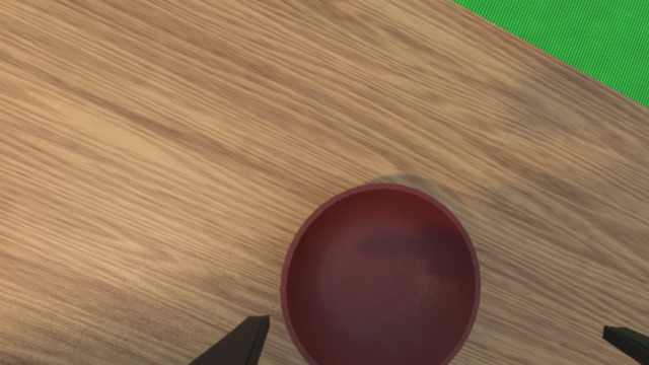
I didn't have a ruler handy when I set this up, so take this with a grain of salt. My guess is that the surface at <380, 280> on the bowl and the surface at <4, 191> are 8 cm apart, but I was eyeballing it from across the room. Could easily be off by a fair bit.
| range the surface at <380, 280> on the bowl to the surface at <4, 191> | 20.8 cm |
